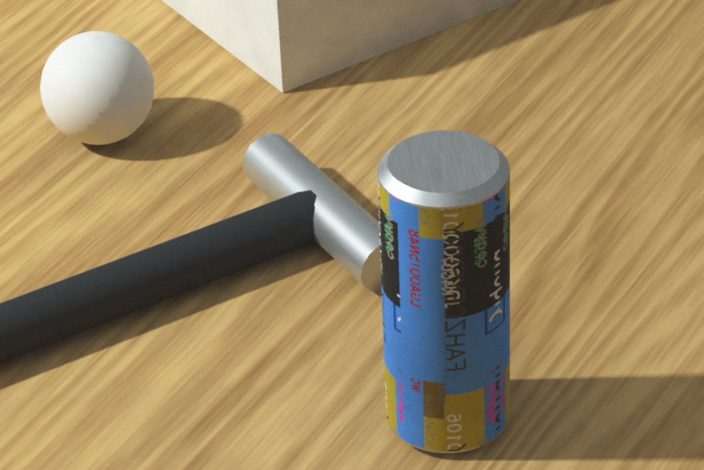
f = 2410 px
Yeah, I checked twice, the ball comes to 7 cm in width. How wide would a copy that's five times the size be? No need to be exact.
35 cm
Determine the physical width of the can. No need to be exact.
7 cm
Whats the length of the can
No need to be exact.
18 cm
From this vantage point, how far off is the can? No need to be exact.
121 cm
